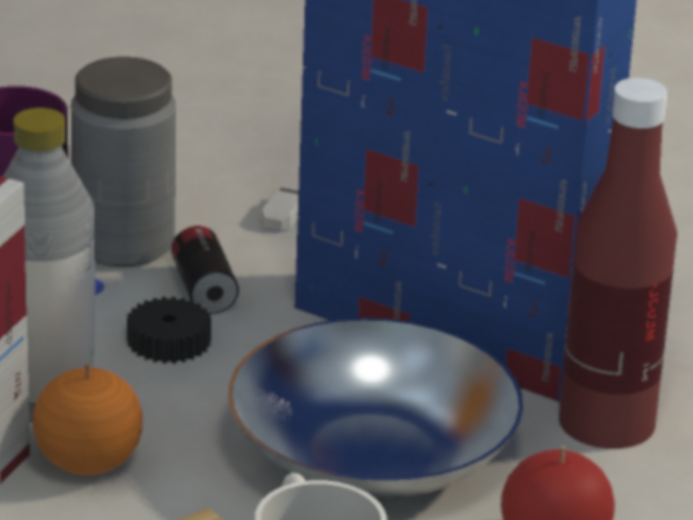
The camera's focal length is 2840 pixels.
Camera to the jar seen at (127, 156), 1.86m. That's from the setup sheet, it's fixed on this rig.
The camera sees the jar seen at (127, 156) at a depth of 1.86m.
